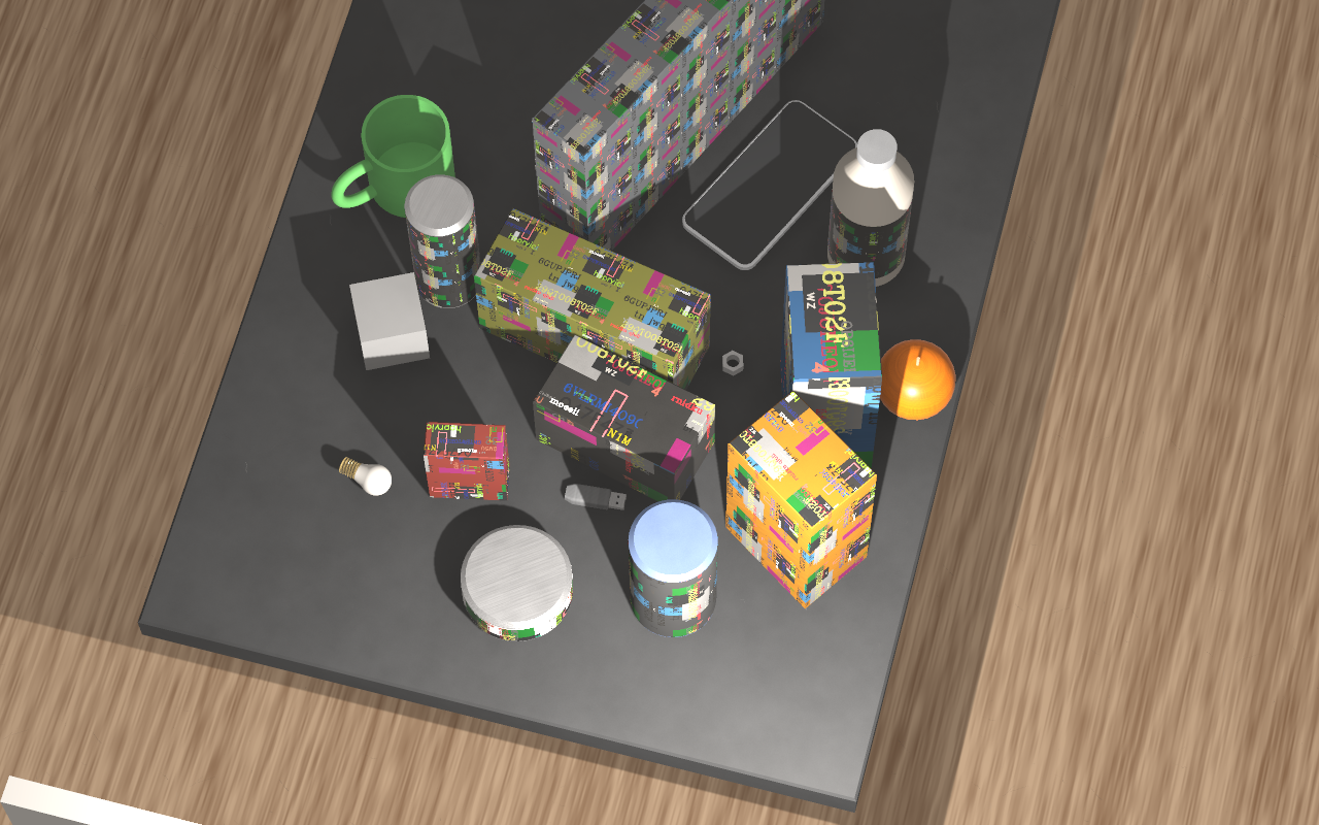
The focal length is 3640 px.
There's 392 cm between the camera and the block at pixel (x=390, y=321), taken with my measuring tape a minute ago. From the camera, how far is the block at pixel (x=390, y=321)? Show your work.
Distance: about 392.0 cm (given)
There's nothing to calculate: the depth is 392.0 cm.
